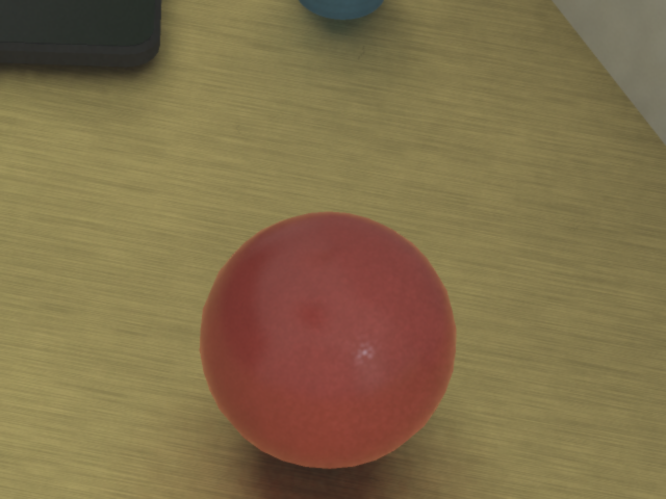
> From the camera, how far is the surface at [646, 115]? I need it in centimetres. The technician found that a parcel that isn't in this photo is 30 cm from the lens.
88.6 cm.
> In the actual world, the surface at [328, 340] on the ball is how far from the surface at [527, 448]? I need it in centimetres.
8.3 cm.
